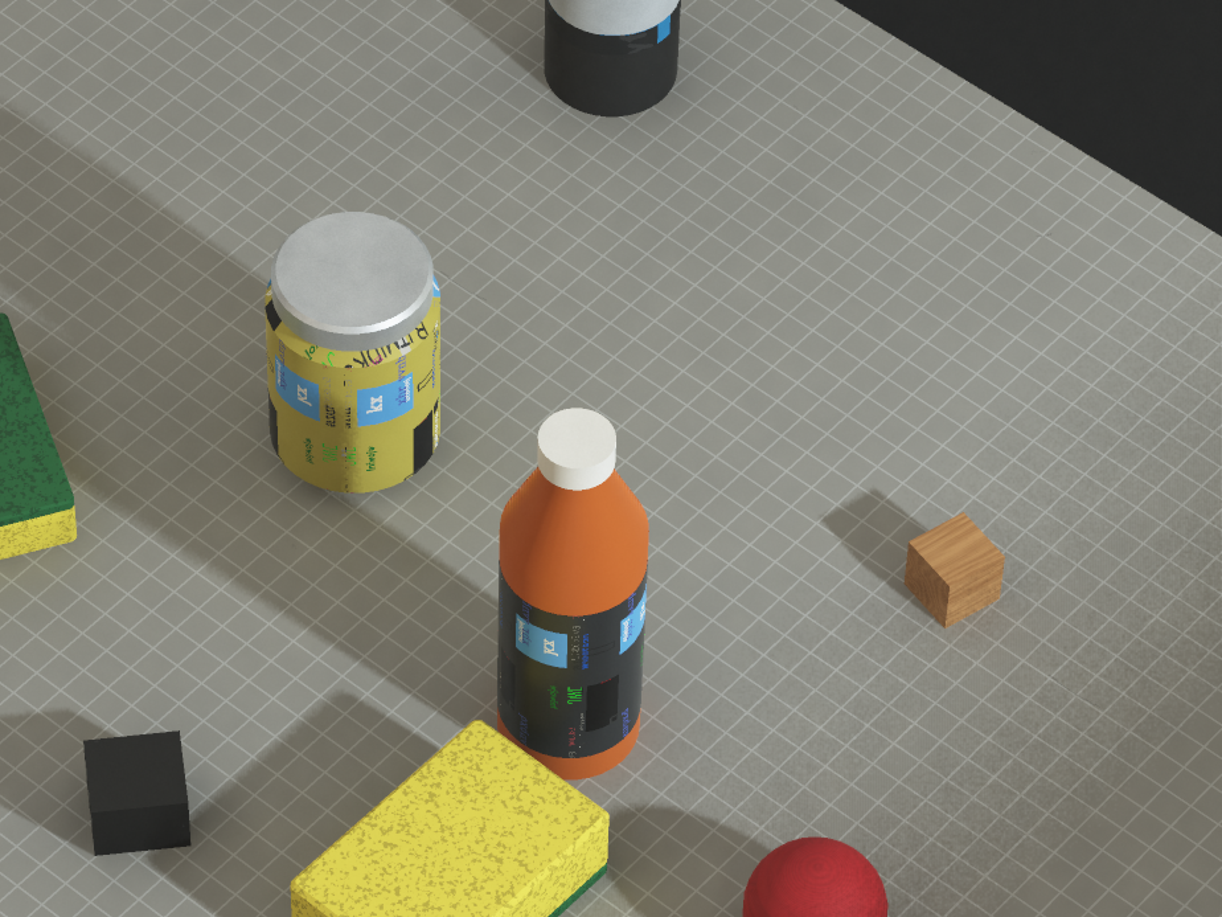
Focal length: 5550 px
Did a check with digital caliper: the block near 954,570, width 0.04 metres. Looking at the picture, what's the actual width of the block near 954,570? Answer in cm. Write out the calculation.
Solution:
True size: about 4.0 cm (from the question)
So the width is 4.0 cm.
